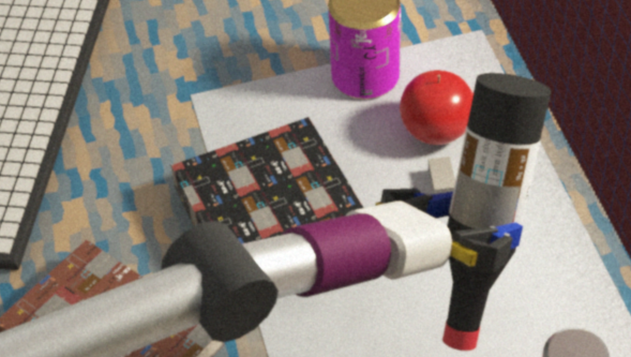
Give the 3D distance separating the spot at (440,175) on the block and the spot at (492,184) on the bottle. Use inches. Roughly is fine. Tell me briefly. About 11 in, straight-line.
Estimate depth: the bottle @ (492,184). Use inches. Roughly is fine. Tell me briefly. About 41 in.
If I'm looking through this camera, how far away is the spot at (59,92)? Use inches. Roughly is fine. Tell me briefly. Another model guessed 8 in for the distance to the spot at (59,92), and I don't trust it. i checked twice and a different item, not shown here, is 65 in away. That's 55 in.
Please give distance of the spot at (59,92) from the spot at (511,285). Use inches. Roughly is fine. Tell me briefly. I get 21 in.
